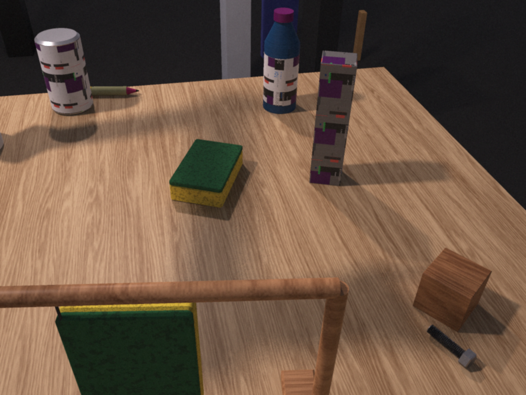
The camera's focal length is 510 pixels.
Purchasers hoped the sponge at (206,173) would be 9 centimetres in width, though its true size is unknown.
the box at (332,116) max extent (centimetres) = 18
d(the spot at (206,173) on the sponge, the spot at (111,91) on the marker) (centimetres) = 32
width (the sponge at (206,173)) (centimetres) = 8
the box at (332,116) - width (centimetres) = 4
